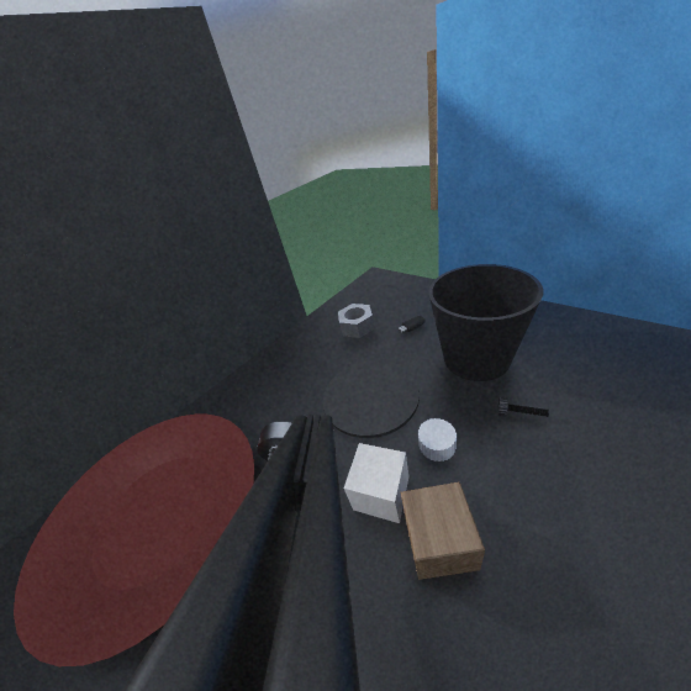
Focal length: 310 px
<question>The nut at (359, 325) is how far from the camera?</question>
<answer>around 348 mm</answer>
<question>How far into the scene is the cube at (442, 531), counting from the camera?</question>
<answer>around 164 mm</answer>
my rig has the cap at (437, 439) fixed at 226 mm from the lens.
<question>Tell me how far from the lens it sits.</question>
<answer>226 mm</answer>
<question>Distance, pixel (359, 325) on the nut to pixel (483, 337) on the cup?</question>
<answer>around 145 mm</answer>
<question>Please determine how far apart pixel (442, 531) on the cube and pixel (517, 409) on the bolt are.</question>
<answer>around 122 mm</answer>
